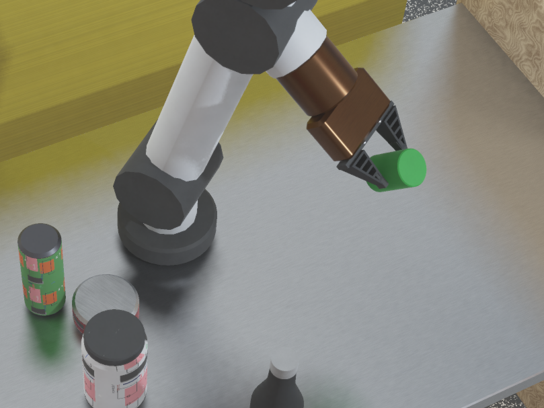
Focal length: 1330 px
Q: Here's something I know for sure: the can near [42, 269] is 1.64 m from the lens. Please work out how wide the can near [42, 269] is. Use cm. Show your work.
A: Depth = 164.0 cm (as stated)
Opposite edges: (21, 271), (63, 267)
Span in pixels = √((63 - 21)² + (271 - 267)²) = 42 px
Real span = depth · span in pixels / focal length = 164.0 · 42 / 1330 = 5.2 cm
